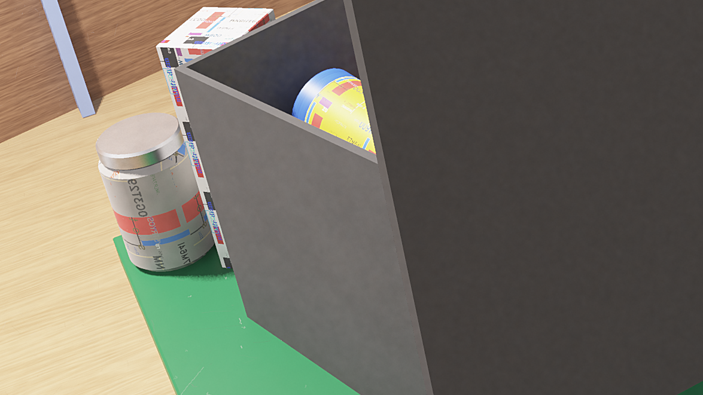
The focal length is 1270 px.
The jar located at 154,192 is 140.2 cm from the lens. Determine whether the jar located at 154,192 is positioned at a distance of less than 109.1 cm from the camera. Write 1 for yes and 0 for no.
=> 0
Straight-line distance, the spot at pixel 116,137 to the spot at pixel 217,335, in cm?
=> Around 25.8 cm
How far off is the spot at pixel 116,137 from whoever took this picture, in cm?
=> Around 142.3 cm
